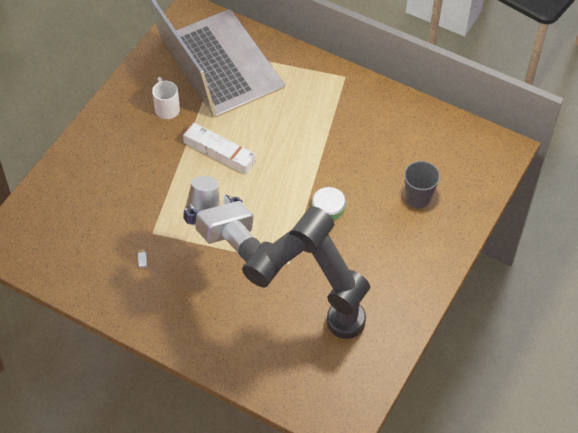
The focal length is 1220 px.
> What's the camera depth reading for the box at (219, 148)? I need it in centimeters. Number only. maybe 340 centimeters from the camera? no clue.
315
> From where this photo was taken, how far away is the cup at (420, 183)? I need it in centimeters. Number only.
311
